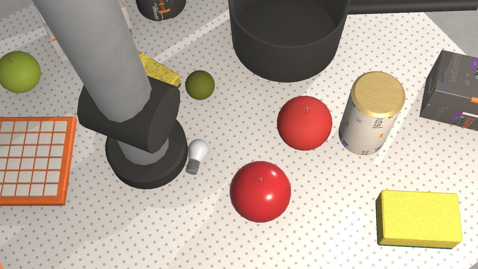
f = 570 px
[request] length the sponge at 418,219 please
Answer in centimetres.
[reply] It comes to about 10.2 cm.
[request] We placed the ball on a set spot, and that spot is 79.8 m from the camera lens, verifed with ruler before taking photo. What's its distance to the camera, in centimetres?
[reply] That 79.8 m doesn't fit this picture. I'd estimate 79.8 cm.
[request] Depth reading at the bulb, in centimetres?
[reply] It's roughly 76.9 cm from the lens.
